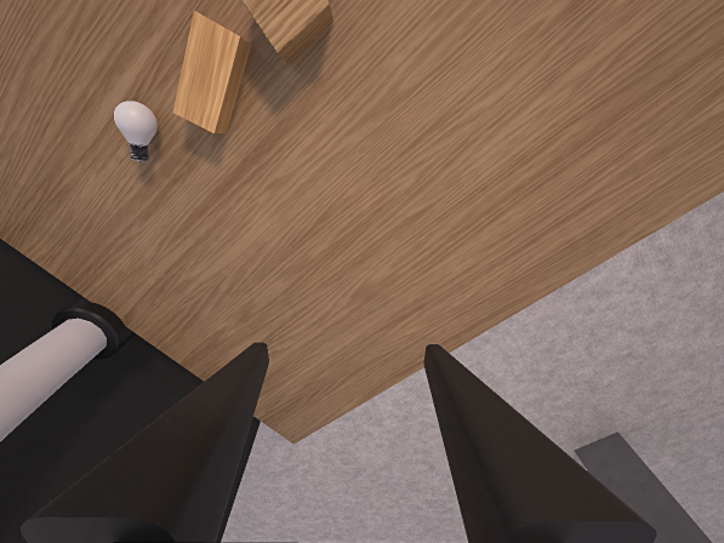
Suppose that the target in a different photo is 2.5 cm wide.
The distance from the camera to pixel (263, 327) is 42.8 cm.
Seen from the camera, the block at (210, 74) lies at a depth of 26.6 cm.
